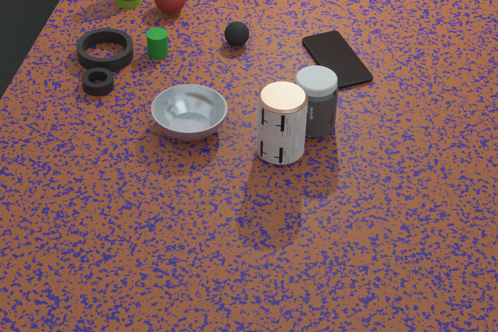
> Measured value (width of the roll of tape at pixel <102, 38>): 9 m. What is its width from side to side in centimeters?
That 9 m doesn't fit this picture. I'd estimate 9 centimetres.
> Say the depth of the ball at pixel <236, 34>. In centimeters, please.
180 centimetres
